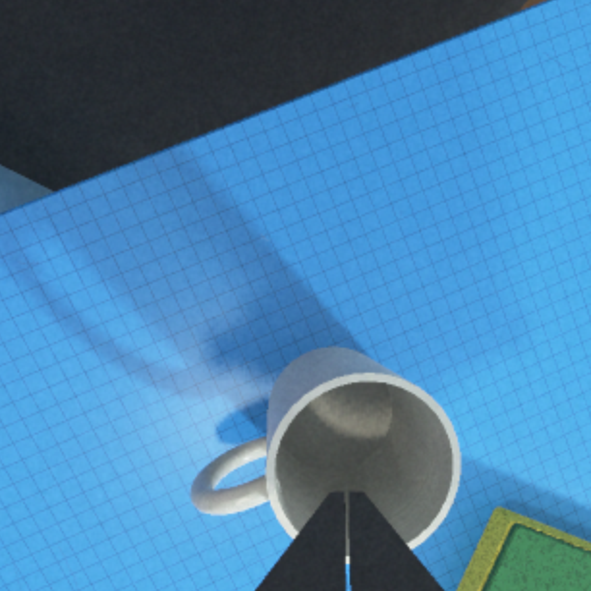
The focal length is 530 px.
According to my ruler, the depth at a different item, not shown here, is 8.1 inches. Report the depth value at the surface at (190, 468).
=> ~11.3 inches
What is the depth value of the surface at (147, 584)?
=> ~11.3 inches
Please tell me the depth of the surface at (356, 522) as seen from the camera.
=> ~5.4 inches
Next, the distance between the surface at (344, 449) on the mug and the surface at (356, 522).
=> ~6 inches
